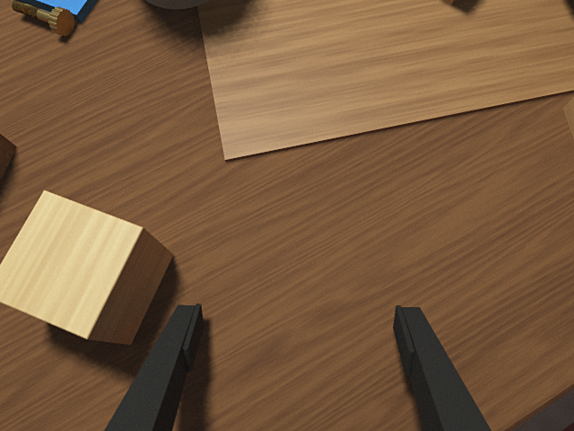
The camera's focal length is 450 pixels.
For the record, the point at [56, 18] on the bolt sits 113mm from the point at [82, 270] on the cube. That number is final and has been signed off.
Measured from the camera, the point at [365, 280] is 149mm away.
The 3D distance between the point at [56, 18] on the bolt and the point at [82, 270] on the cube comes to 113mm.
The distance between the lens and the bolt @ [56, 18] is 176mm.
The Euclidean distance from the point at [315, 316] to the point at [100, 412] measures 73mm.
